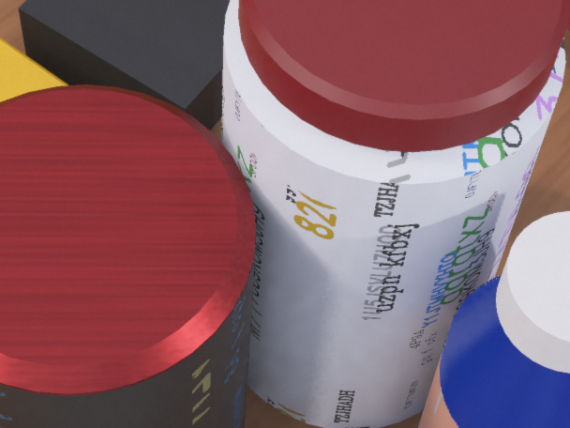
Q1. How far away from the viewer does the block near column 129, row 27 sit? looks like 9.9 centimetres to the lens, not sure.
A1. 43.4 centimetres or so.

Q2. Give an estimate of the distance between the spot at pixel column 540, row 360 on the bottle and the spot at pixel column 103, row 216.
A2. That's roughly 9.3 centimetres.

